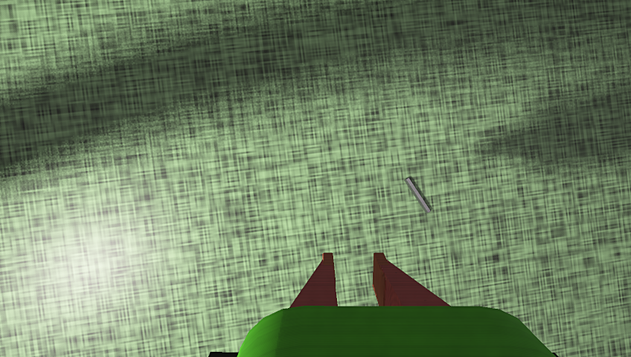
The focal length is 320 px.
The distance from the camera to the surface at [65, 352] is 13 inches.
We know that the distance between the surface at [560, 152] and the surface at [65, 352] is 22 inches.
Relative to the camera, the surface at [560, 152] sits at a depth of 14 inches.
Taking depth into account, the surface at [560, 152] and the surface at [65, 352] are 22 inches apart.
